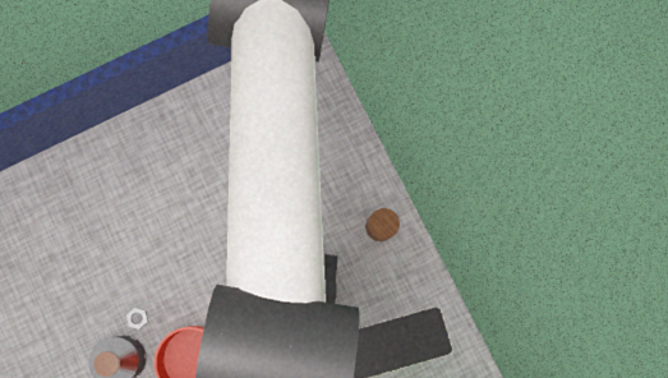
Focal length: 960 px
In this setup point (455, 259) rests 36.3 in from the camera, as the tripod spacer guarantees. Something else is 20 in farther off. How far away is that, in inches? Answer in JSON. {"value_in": 56.3}
